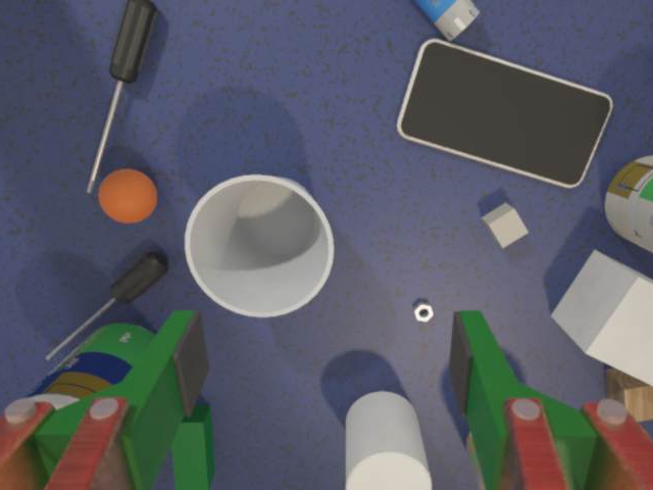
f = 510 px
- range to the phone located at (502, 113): 35.9 centimetres.
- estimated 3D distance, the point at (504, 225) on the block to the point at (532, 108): 8.4 centimetres.
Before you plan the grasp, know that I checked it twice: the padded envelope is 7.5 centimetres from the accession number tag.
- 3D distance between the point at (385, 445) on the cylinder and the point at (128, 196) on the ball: 24.9 centimetres.
